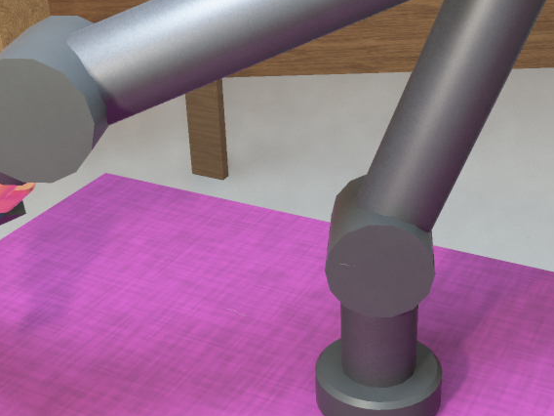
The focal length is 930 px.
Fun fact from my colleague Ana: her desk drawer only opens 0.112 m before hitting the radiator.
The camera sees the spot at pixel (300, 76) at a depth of 3.912 m.
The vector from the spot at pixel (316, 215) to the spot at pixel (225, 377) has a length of 2.041 m.
